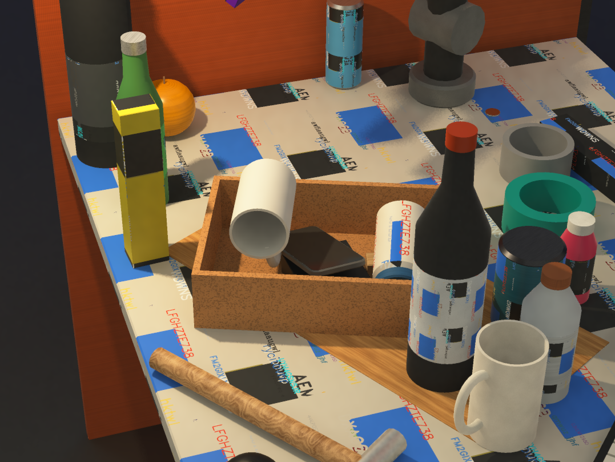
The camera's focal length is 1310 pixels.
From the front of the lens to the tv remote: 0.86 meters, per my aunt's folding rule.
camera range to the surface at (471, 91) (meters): 1.9
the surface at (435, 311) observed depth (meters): 1.3
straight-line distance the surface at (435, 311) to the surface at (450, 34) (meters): 0.6
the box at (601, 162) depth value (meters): 1.7
